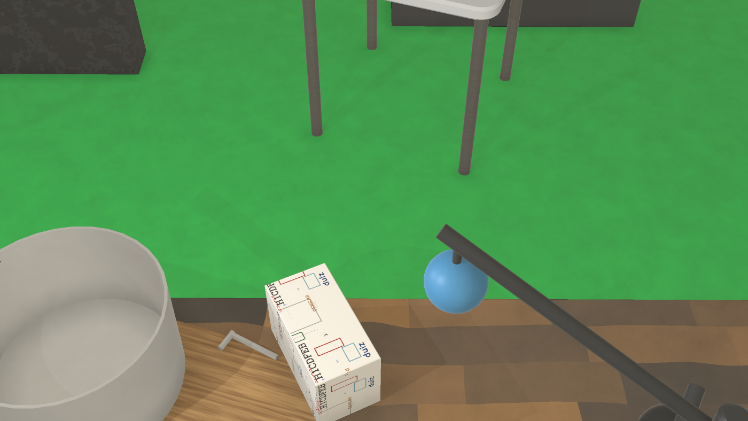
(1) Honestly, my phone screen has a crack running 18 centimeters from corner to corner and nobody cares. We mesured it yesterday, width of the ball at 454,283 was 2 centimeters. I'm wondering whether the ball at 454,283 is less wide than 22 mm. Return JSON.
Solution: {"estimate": true}
